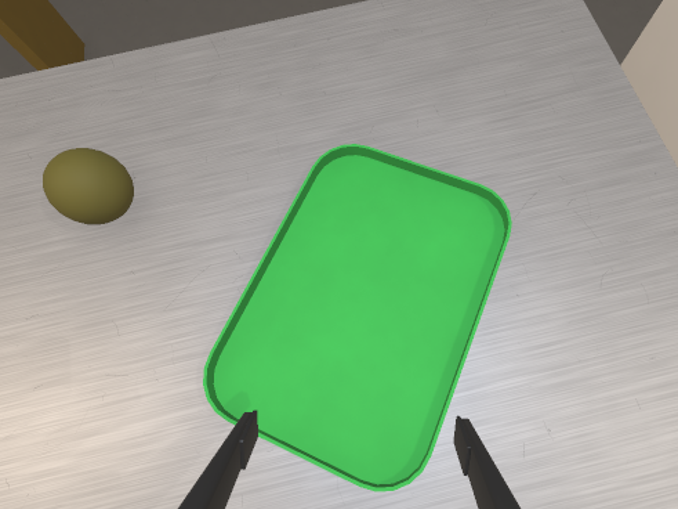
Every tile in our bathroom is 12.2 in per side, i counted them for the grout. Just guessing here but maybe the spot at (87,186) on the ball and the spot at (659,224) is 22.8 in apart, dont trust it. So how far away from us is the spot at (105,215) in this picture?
~14.6 in
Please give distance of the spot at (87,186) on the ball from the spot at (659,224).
~19.4 in
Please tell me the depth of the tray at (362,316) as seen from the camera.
~13.2 in
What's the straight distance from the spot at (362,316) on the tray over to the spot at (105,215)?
~9.5 in
